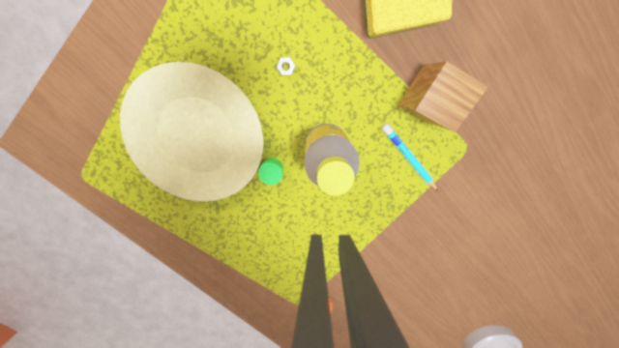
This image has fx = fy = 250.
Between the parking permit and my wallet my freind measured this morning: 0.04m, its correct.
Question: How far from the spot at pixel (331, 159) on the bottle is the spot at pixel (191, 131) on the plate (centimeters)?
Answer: Around 19 cm, point to point.

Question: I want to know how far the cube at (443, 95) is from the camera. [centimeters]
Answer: That's 23.8 cm.

